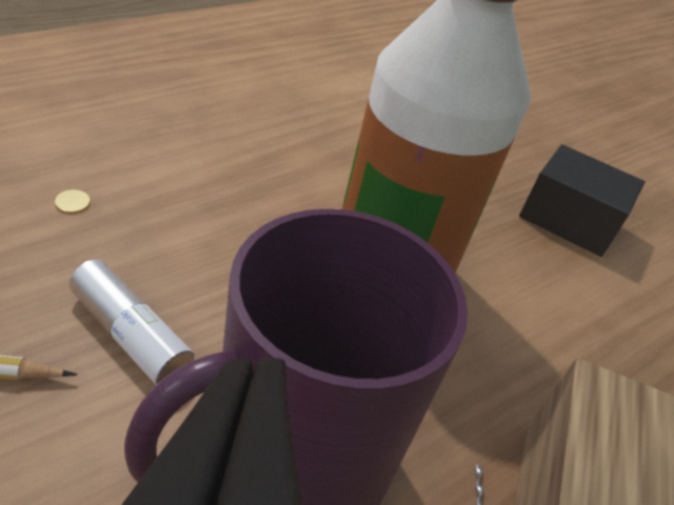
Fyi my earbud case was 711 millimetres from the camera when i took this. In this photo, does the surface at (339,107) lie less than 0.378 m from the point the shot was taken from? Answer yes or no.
No
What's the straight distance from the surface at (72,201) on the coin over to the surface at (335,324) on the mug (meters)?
About 0.182 m
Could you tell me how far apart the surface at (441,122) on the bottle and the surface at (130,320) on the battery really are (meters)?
About 0.158 m
